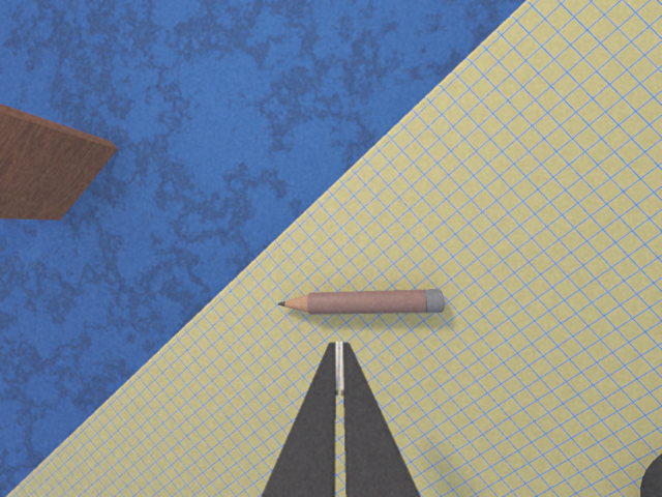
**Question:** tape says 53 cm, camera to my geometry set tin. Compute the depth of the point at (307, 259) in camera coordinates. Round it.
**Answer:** ~22 cm

